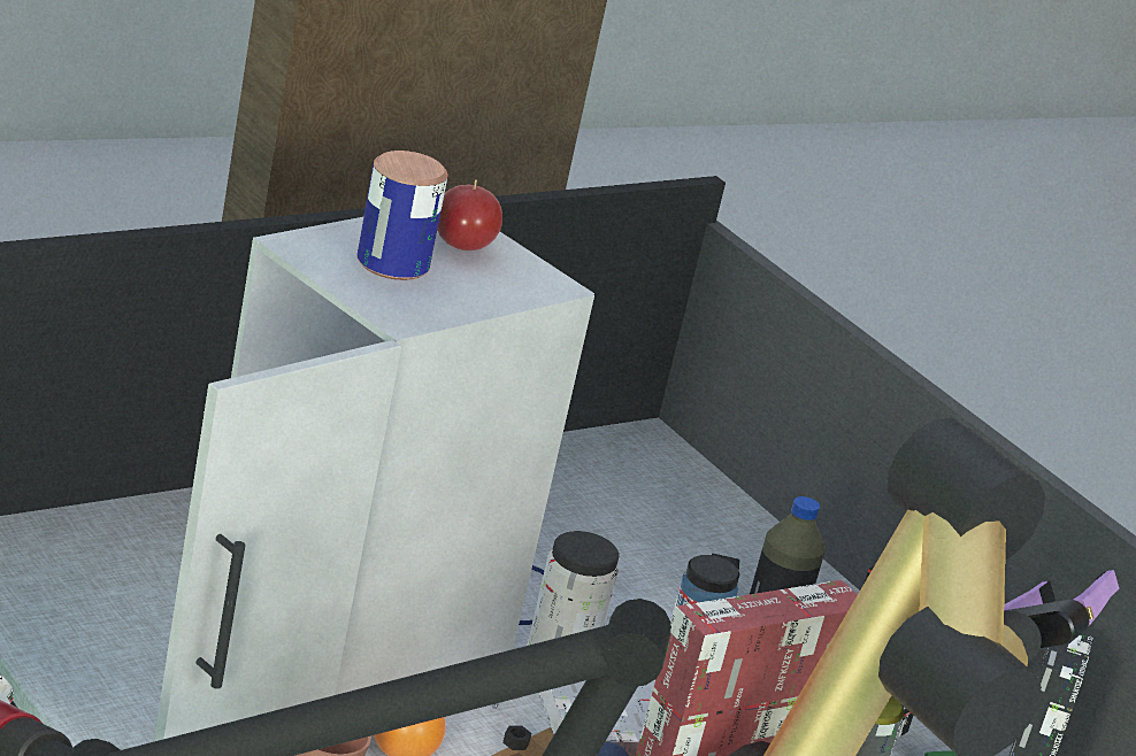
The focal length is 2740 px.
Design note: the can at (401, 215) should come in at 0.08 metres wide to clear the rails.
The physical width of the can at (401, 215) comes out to 0.07 metres.
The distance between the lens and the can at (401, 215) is 2.67 metres.
